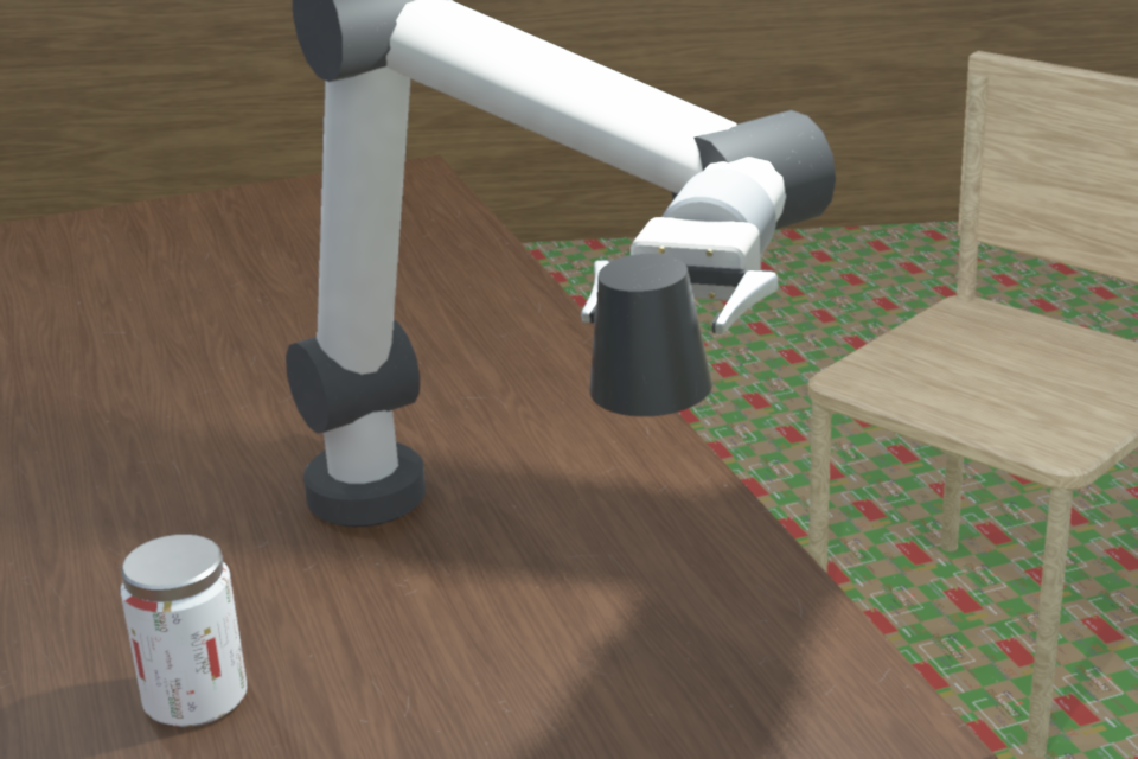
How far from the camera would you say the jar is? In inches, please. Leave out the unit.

49.5

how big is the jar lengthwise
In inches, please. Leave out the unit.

5.7

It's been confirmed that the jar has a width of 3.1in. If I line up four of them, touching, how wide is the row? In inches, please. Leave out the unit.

12.4

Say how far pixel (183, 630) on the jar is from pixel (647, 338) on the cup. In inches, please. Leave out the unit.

17.6

